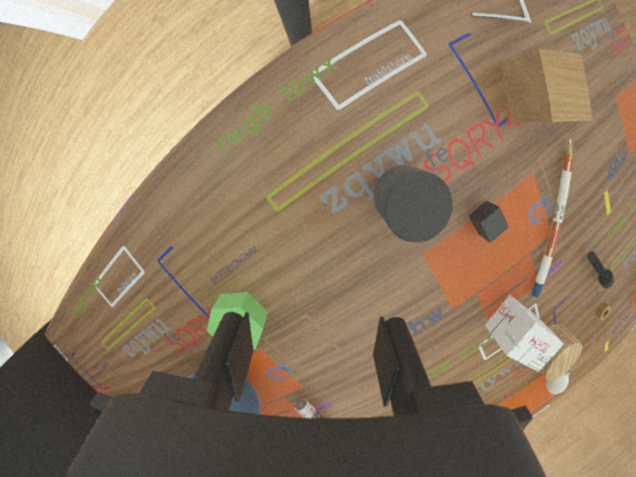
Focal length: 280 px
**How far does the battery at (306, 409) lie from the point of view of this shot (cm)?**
roughly 22.9 centimeters

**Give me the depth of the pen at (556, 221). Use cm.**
roughly 16.8 centimeters

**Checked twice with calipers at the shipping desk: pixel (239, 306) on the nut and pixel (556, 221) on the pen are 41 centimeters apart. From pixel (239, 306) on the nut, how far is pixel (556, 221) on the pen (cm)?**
41 centimeters

